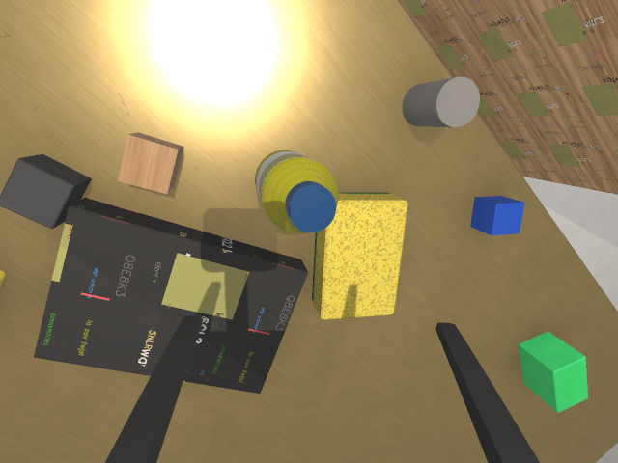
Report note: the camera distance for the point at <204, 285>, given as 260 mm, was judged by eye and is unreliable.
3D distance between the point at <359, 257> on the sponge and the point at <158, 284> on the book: 171 mm
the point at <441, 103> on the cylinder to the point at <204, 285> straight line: 240 mm
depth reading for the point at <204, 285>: 303 mm
